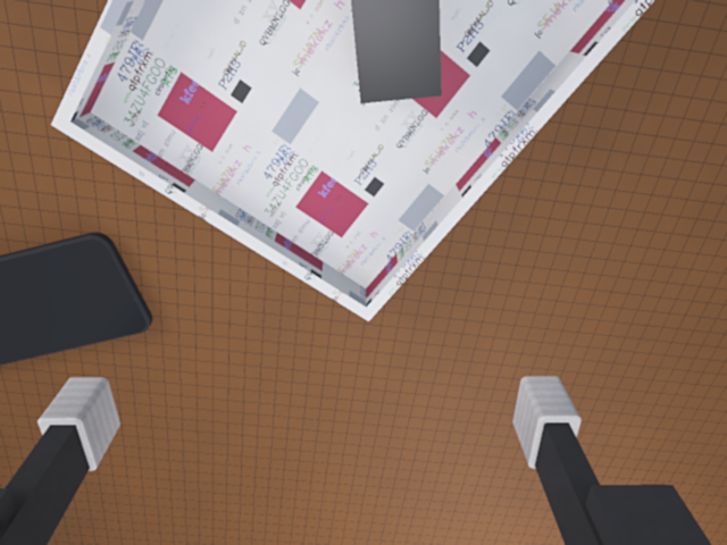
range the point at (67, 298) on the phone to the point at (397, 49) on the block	24 centimetres.
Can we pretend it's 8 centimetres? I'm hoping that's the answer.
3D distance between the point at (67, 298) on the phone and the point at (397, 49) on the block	24 centimetres.
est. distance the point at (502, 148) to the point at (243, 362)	21 centimetres.
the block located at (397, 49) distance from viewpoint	22 centimetres.
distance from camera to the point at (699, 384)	37 centimetres.
